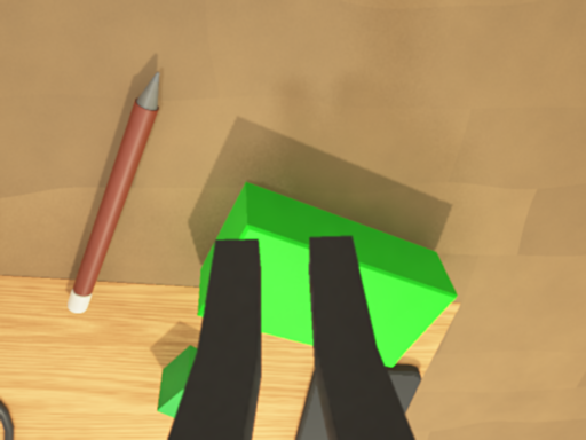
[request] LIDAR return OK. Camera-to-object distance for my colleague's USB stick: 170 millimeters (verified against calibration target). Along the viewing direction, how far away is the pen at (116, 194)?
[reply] ~210 millimeters
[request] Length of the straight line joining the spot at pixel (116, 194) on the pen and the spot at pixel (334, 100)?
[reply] ~98 millimeters
